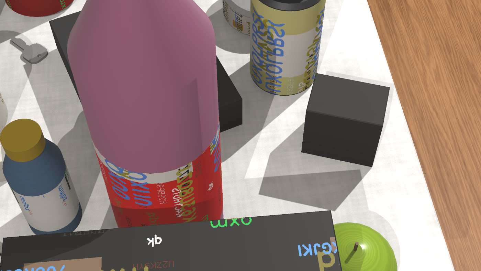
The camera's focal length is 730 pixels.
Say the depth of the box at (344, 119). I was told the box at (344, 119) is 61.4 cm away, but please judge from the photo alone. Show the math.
True span ≈ 6.5 cm
Endpoints: (305, 112), (382, 127)
Apparent span = √((382 - 305)² + (127 - 112)²) = 78 px
Depth = focal length × true span / apparent span = 730 × 6.5 / 78 = 60.8 cm
